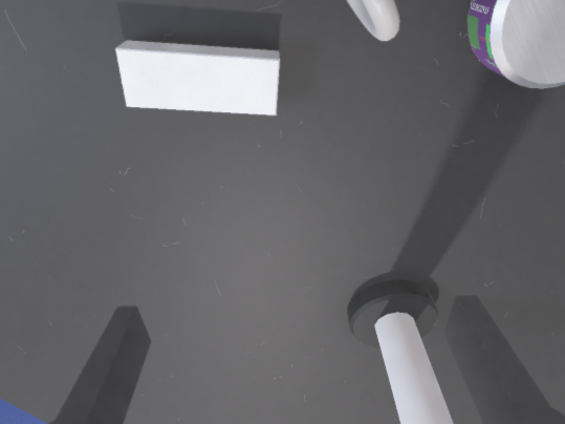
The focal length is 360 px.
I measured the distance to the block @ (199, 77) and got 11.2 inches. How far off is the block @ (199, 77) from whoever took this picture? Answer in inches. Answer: 11.2
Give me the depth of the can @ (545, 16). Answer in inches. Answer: 9.8
